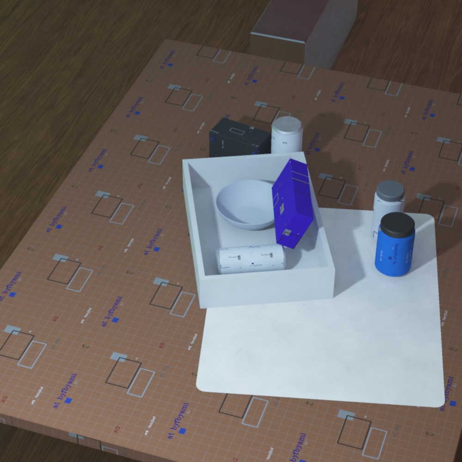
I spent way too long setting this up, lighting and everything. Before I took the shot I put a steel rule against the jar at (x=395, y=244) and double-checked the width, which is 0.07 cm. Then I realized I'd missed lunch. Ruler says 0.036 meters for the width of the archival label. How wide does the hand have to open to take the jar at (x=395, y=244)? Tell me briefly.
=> That 0.07 cm doesn't fit this picture. I'd estimate 0.07 meters.
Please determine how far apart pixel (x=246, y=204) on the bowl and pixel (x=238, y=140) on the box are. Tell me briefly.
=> Looks like 0.15 meters.
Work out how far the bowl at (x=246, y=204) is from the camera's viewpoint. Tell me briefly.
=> 2.66 meters from the camera.
